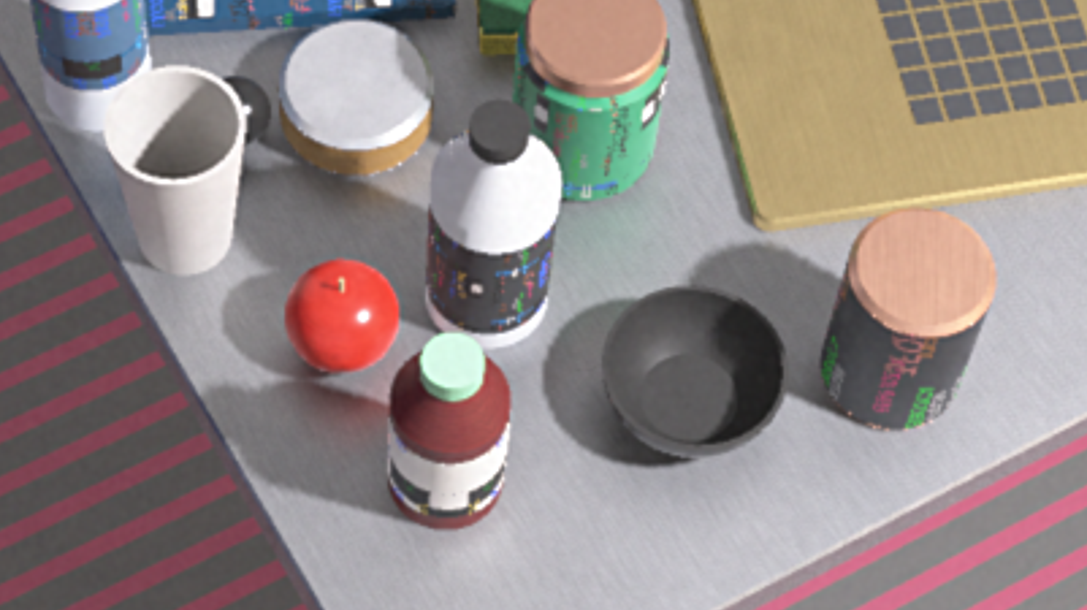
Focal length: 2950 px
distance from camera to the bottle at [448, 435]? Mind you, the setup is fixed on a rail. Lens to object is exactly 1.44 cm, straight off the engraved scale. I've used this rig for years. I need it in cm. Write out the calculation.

1.44 cm can't be right, so I'll go by the picture.
Physical span ≈ 5.7 cm
Edge pixels: (389, 426), (506, 437)
Apparent span = √((506 - 389)² + (437 - 426)²) = 118 px
Depth = focal length · physical span / apparent span = 2950 · 5.7 / 118 = 142.5 cm
